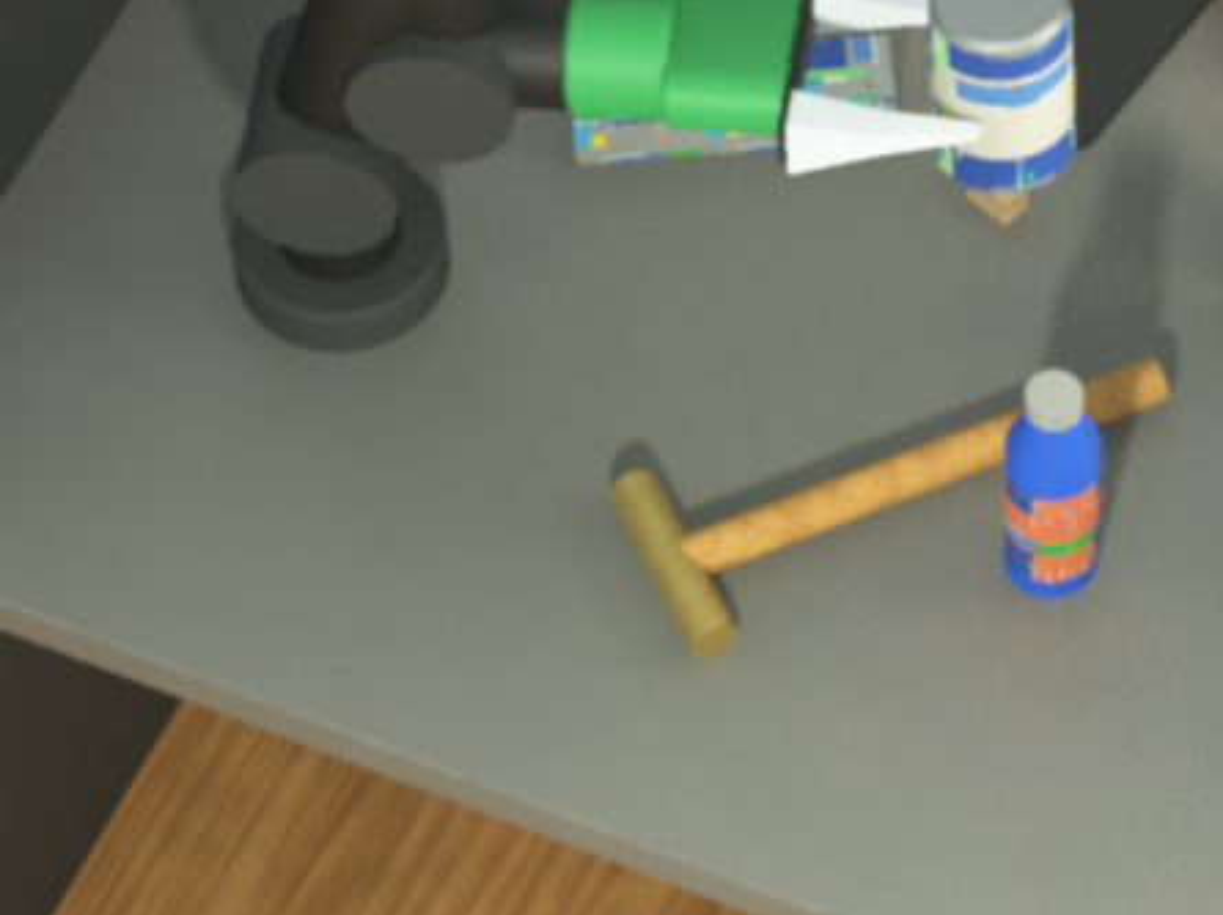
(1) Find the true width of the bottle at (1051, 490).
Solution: 5 centimeters
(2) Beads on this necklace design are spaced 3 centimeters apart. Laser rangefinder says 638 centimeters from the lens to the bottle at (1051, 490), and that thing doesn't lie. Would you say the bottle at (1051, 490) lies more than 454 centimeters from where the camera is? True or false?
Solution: true
